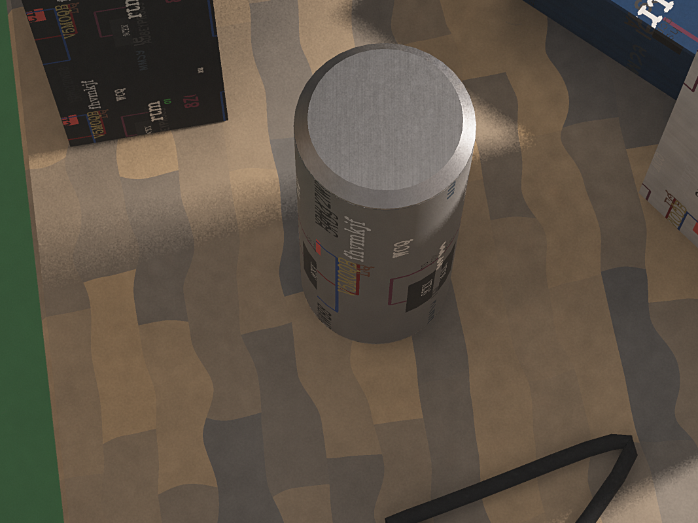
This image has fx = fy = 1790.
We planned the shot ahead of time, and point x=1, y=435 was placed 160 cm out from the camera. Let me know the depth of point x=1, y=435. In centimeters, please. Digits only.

160

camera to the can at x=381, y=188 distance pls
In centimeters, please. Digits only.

51.9

